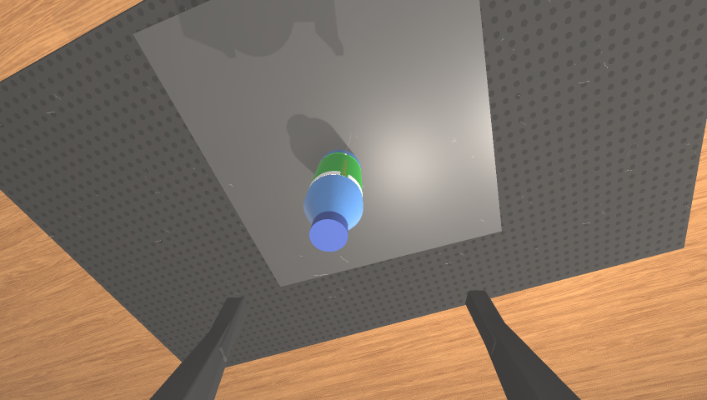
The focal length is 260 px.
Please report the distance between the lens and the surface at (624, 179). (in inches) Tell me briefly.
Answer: Roughly 13.8 inches from the viewpoint.
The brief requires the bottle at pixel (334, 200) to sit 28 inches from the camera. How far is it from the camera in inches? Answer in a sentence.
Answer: I'd say 8.6 inches.
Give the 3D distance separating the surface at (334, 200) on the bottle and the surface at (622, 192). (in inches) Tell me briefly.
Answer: ~16.1 inches
